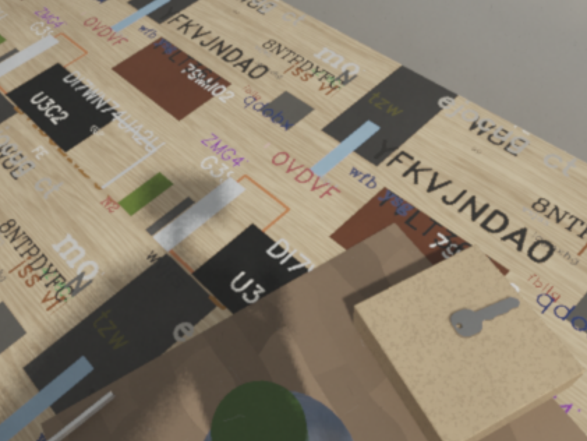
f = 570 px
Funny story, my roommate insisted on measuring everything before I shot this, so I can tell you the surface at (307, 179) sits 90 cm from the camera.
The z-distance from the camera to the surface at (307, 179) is 90 cm.
